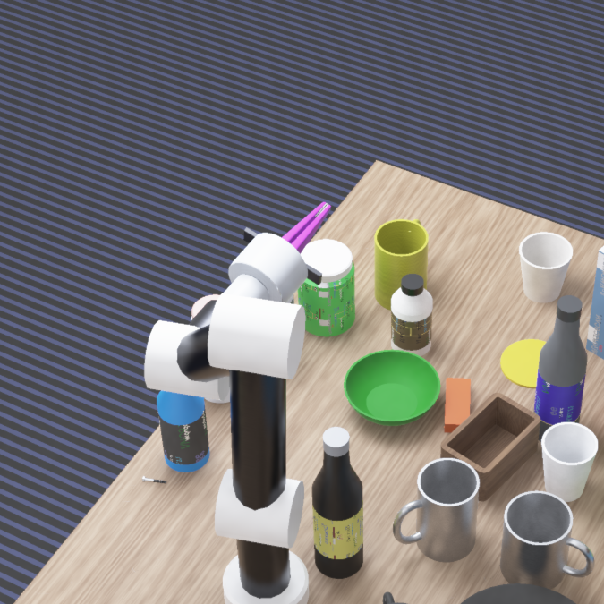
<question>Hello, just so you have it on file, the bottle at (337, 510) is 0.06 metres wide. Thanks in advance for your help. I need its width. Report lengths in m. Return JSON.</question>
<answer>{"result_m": 0.06}</answer>
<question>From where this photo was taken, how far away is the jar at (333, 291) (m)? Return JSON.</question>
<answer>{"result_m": 2.39}</answer>
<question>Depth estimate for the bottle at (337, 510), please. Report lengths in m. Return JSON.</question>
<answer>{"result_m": 2.08}</answer>
